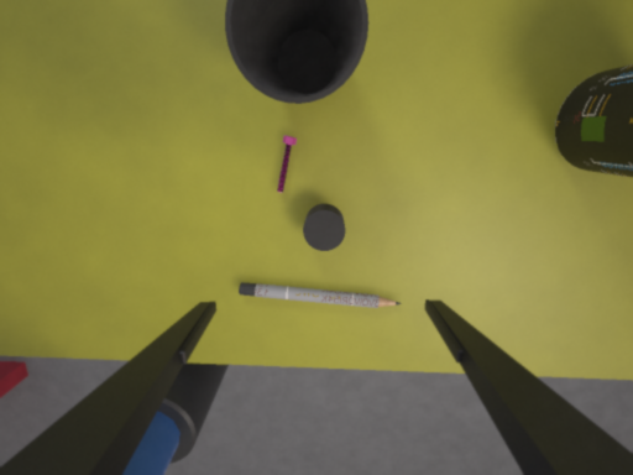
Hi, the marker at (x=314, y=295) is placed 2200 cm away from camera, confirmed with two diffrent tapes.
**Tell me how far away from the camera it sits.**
It looks closer to 30.8 cm, so I'd double-check that 2200 cm.

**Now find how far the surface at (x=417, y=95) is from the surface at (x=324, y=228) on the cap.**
12.5 cm or so.

